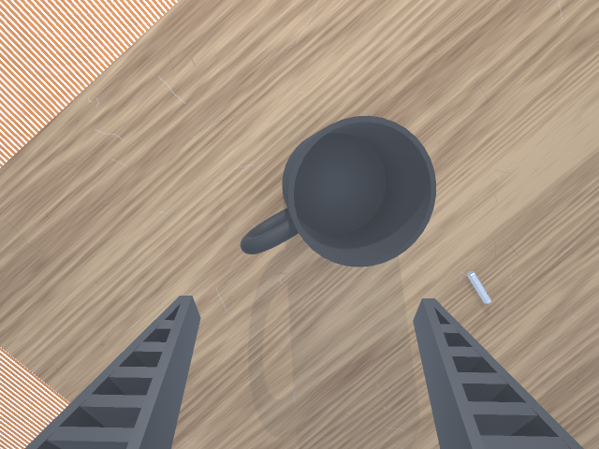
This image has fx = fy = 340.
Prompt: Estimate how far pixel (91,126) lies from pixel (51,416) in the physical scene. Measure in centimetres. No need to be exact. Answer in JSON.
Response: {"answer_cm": 125}

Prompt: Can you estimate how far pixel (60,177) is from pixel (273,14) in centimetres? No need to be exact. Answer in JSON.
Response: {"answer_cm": 18}

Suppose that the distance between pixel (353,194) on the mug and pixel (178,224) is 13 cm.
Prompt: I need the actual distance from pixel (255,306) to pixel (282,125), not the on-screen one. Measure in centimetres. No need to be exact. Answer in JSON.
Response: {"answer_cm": 14}

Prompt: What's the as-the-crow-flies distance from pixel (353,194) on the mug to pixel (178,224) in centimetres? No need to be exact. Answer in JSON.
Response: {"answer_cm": 13}

